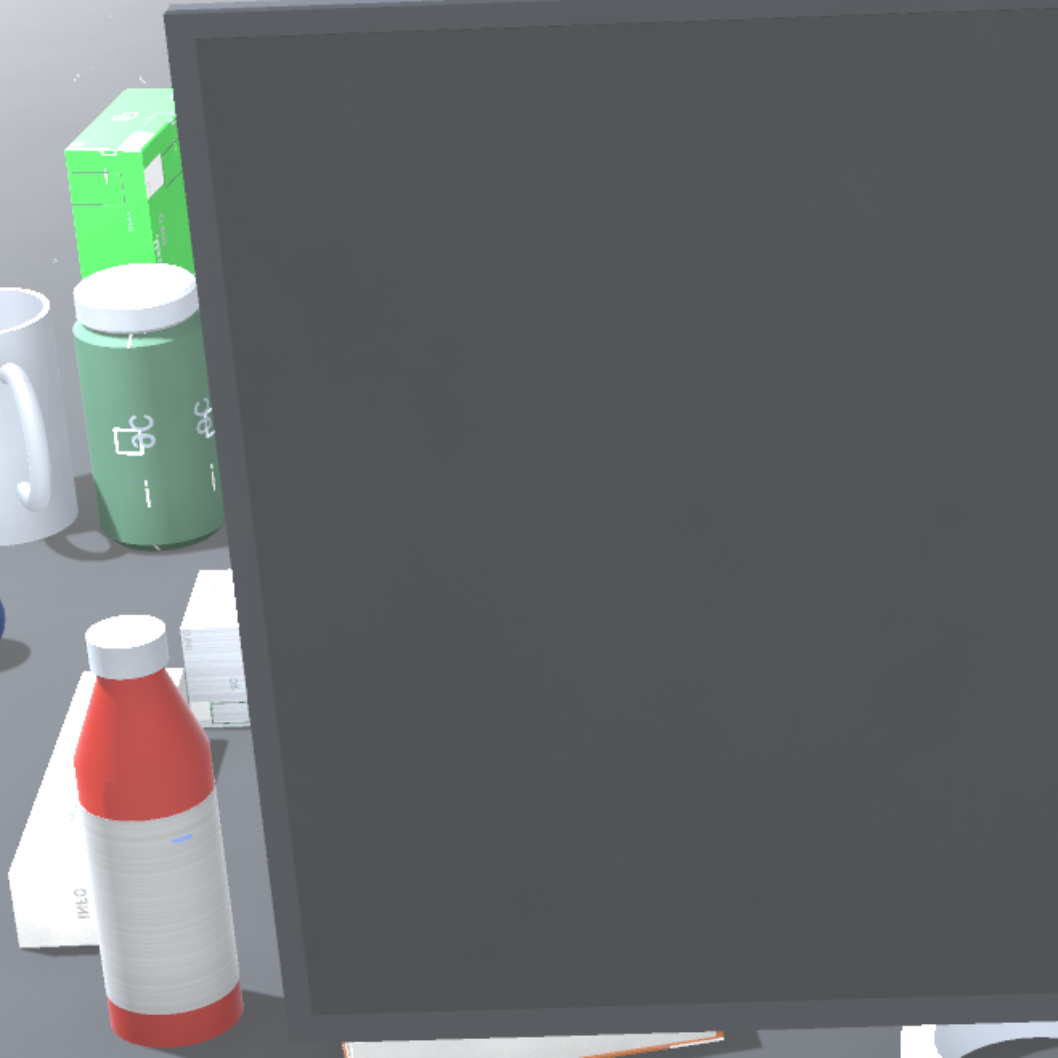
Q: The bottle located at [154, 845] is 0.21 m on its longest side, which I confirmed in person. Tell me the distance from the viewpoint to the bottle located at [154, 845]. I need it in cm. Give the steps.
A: Actual size = 21.0 cm, as given
Edges: (122, 615), (181, 1046)
Size in pixels = sqrt((181 - 122)^2 + (1046 - 615)^2) = 435 px
Focal length ≈ 4570 px
Distance = focal length * actual size / size in pixels = 4570 * 21.0 / 435 = 220.6 cm
